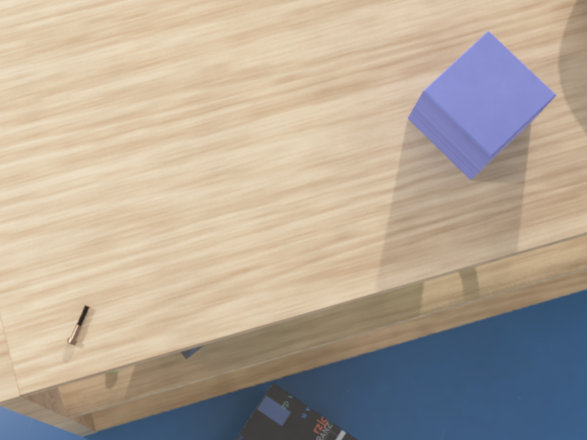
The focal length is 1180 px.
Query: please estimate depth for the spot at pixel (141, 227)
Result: That's 58.7 cm.
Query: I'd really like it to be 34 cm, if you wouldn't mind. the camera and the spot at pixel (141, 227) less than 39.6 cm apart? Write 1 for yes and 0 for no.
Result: 0
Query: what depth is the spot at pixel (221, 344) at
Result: About 78.8 cm.
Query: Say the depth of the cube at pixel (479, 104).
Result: Somewhere near 56.7 cm.
